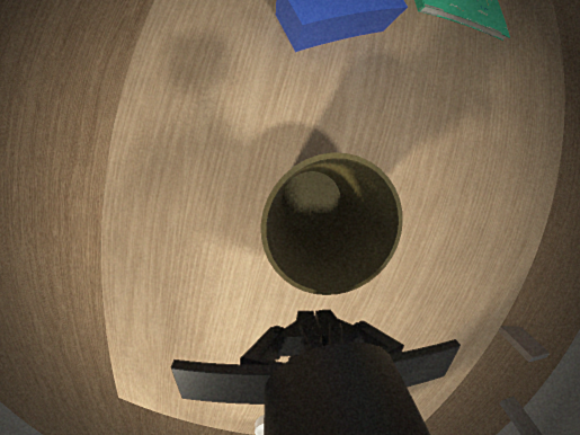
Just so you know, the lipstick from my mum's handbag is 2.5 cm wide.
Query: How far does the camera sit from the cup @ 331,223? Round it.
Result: Approx. 23 cm
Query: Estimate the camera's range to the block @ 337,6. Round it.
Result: Approx. 14 cm
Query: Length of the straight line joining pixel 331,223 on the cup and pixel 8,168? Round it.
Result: Approx. 152 cm
